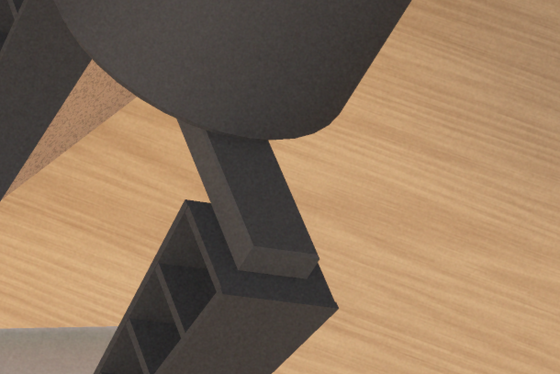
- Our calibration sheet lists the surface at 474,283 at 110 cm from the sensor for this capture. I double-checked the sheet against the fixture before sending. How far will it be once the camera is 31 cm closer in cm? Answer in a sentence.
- It works out to 79 cm.
